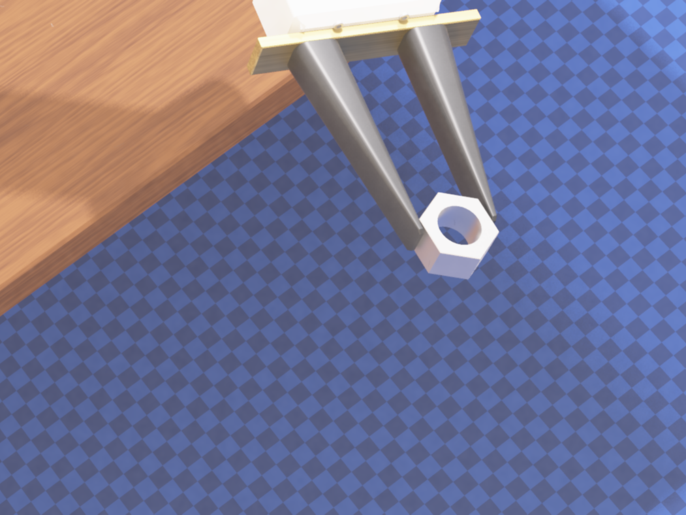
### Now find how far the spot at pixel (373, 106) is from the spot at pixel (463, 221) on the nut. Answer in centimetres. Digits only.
97.5

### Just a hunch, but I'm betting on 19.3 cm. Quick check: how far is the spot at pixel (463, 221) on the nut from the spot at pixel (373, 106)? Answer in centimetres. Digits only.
97.5

